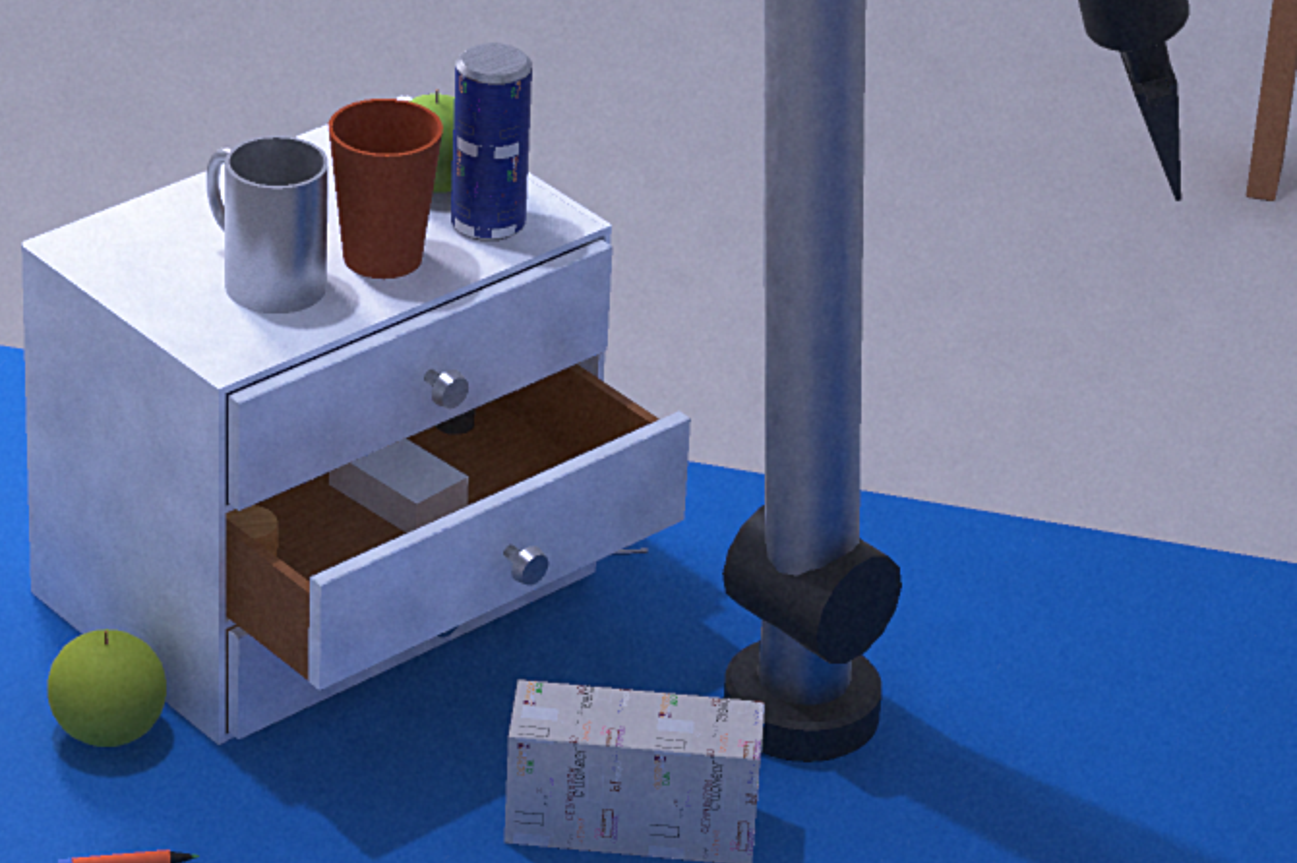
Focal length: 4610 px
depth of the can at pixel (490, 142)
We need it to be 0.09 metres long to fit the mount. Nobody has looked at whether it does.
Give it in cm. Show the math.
Physical size: about 14.1 cm
Edge pixels: (487, 241), (494, 43)
Size in the image = sqrt((494 - 487)^2 + (241 - 43)^2) = 198 px
Depth = focal length * physical size / size in the image = 4610 * 14.1 / 198 = 328.3 cm
